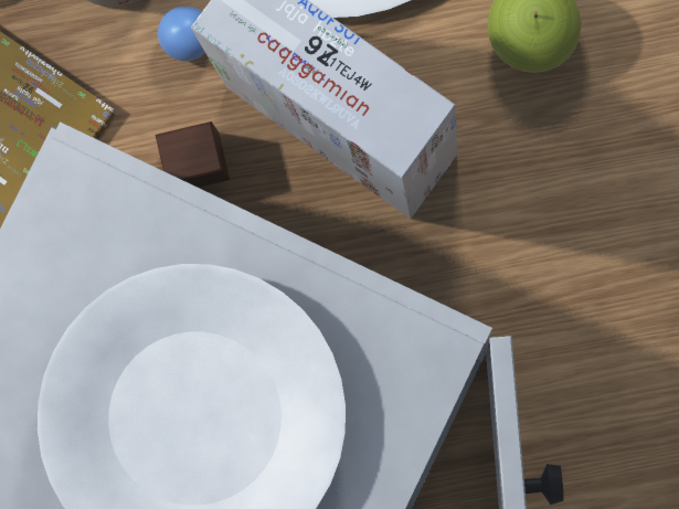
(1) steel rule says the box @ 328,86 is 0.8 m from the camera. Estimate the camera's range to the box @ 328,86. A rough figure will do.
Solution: 0.8 m
